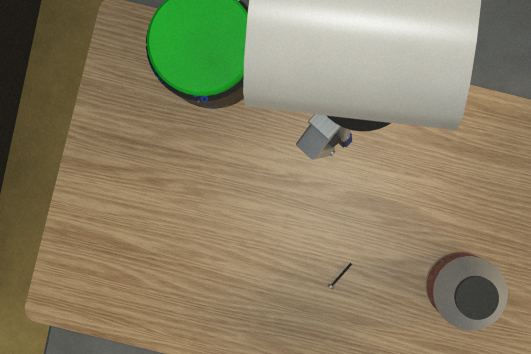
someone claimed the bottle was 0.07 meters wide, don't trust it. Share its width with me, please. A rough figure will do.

Approximately 0.05 meters

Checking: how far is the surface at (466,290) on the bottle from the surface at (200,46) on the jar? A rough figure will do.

Approximately 0.26 meters

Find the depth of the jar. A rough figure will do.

Approximately 0.91 meters

